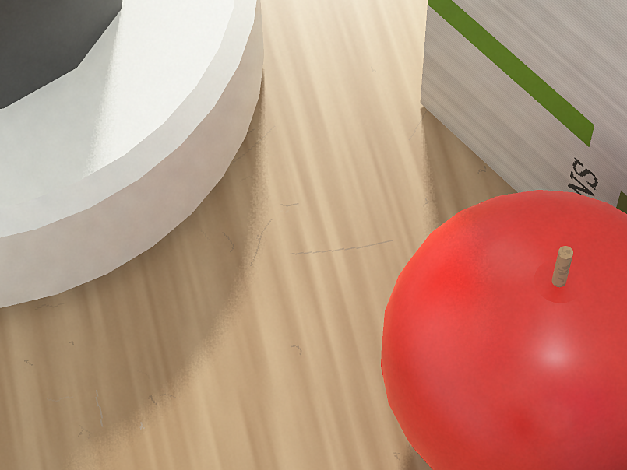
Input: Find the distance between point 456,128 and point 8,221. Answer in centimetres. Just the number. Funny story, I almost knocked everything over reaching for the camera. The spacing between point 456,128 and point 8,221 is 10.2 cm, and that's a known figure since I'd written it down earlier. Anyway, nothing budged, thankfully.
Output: 10.2
